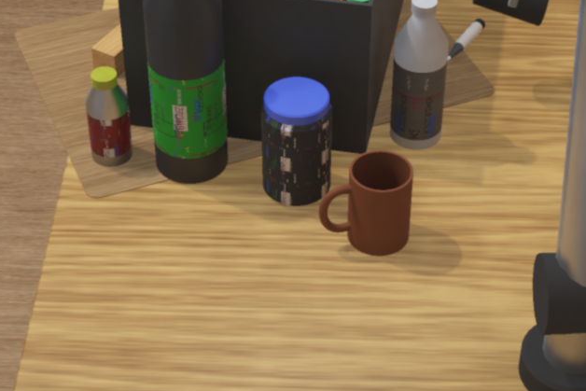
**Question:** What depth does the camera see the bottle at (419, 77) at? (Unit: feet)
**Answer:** around 5.6 ft

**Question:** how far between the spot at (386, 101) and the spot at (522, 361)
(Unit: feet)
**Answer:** around 1.6 ft

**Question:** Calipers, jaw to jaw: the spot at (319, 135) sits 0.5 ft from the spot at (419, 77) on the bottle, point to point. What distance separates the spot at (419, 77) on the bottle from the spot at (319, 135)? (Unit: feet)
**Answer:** 0.5 ft

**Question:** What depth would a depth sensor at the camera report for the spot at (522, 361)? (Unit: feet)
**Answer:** around 4.8 ft

